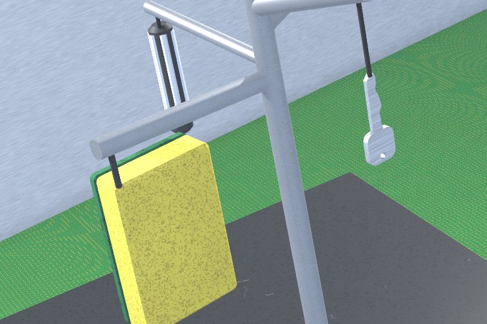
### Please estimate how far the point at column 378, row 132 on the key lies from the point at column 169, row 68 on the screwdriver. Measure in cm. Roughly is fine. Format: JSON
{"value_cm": 20}

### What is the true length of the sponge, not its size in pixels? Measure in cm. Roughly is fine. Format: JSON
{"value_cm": 10}

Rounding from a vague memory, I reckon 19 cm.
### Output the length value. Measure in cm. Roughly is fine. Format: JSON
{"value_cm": 10}

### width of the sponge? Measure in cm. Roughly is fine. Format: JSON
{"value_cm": 7}

